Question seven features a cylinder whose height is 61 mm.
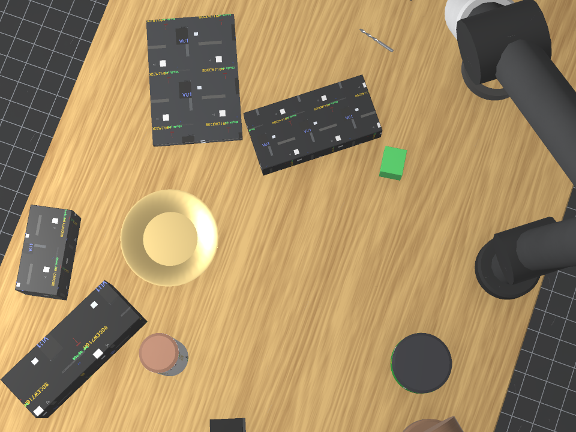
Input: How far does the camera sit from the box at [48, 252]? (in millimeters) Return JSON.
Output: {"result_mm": 1550}
